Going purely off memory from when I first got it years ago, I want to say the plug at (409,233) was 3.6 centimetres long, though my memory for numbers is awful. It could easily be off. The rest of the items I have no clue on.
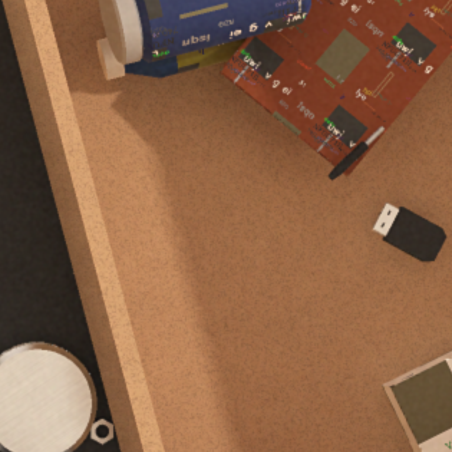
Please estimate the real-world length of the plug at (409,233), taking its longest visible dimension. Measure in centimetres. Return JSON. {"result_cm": 5.2}
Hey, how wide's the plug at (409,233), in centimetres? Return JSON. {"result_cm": 2.8}
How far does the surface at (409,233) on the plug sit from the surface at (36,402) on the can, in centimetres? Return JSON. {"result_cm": 30.4}
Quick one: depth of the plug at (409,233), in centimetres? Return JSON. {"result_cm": 118.6}
